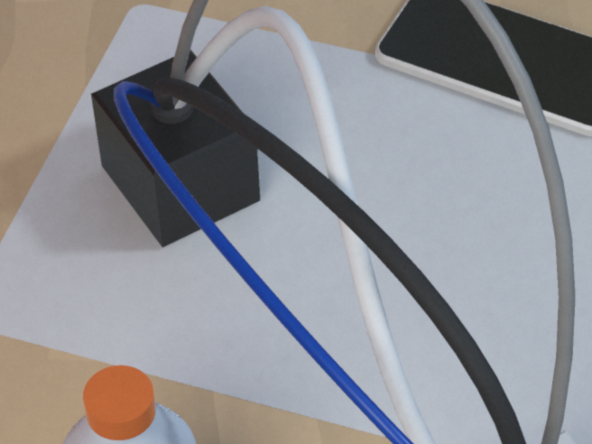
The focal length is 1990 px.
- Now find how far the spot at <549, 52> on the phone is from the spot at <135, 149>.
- Around 0.269m.
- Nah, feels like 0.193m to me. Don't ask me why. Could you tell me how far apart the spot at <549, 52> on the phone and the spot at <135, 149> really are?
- Around 0.269m.
